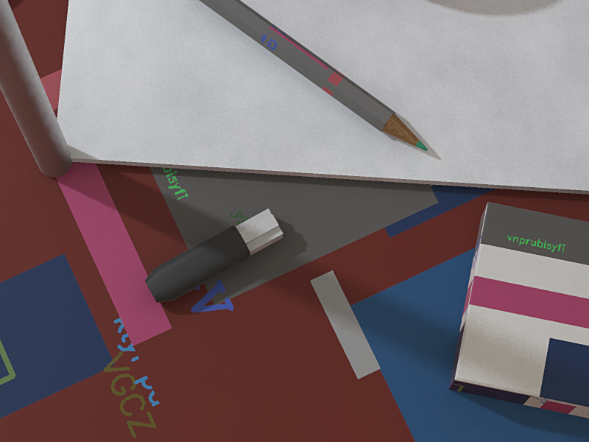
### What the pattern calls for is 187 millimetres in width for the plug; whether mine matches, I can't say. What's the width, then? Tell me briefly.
It measures about 14 millimetres.

